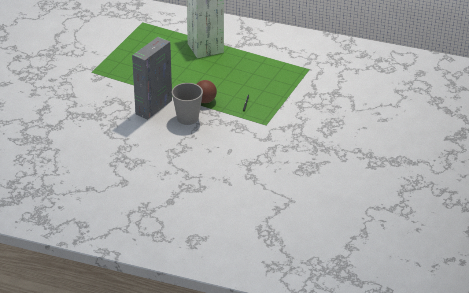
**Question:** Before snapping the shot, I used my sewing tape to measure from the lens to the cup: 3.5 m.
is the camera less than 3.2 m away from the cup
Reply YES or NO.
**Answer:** NO

